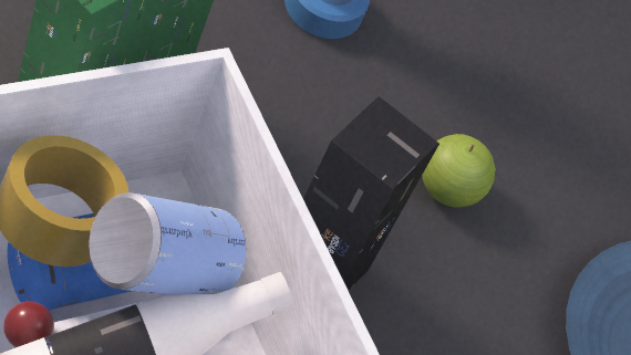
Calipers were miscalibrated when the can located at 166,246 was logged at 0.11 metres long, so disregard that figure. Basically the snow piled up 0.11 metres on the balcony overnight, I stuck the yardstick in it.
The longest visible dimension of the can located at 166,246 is 0.13 metres.
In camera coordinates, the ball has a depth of 1.37 metres.
